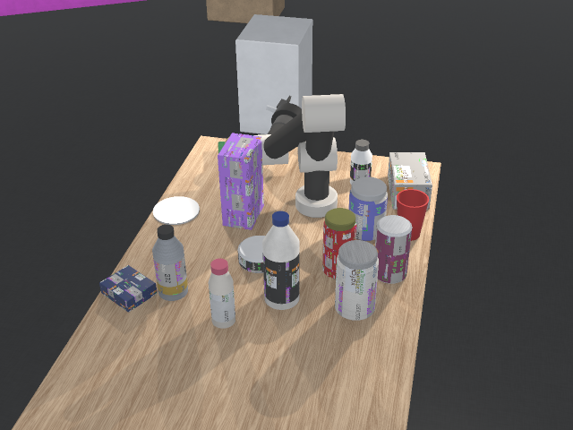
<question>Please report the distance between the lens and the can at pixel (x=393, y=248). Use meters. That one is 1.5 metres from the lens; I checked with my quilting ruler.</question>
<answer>1.5</answer>
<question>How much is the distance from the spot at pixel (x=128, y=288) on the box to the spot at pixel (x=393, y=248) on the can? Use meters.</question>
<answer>0.53</answer>
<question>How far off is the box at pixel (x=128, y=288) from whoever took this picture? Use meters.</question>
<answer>1.51</answer>
